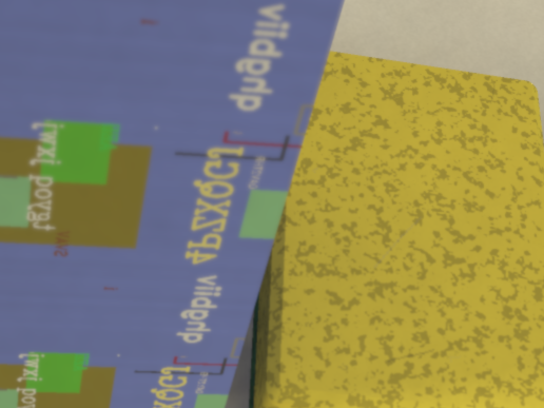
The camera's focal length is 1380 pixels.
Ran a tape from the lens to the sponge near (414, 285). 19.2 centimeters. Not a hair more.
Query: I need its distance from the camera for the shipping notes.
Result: The sponge near (414, 285) sits 19.2 centimeters from the camera.
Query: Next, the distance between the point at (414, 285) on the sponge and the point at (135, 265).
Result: The straight-line distance between the point at (414, 285) on the sponge and the point at (135, 265) is 5.6 centimeters.
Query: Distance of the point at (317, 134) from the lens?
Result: The z-distance from the camera to the point at (317, 134) is 20.6 centimeters.
